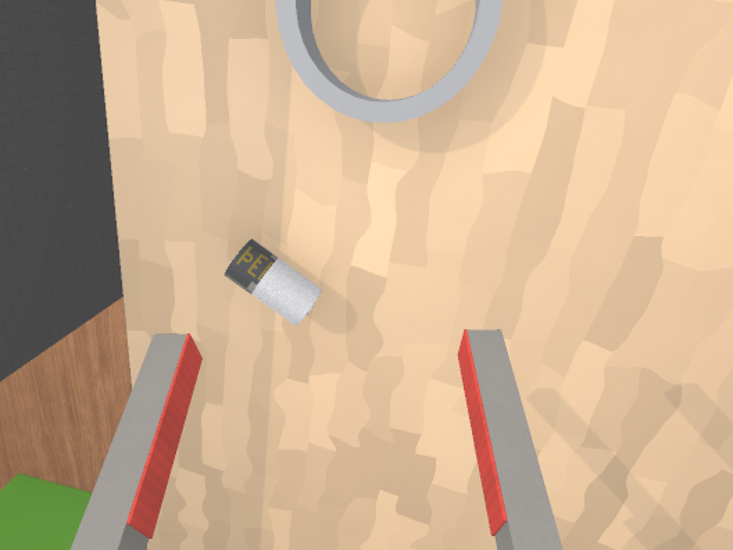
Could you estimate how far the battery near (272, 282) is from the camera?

9.4 inches.

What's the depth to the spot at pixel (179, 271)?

10.8 inches.

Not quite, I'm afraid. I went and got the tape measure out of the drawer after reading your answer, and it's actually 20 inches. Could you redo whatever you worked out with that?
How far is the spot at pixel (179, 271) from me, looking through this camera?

20 inches.

